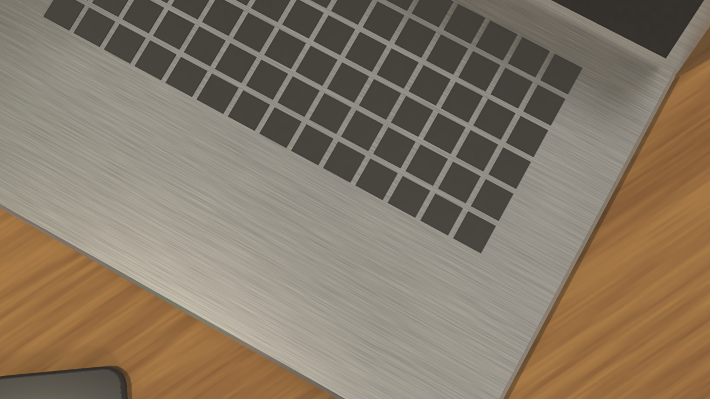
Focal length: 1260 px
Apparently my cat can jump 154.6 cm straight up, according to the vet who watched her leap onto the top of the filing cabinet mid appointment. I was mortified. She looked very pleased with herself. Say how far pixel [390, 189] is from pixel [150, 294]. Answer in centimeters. 13.6
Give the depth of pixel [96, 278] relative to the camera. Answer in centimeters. 65.7
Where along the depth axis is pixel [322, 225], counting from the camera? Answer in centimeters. 64.6
